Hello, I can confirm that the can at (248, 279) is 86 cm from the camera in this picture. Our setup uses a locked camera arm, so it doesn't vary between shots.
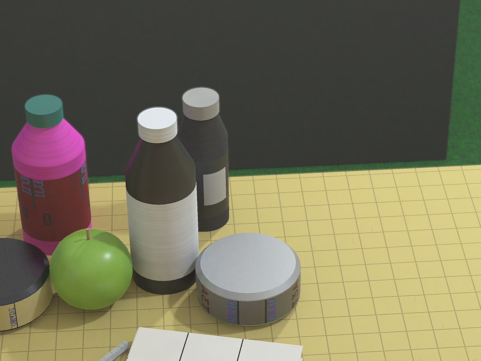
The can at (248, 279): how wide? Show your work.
Distance = 86.0 cm (given)
Endpoints: (196, 279), (300, 279)
Size in the image = 300 - 196 = 104 px
Focal length ~ 1430 px
True size = distance * size in the image / focal length = 86.0 * 104 / 1430 = 6.3 cm
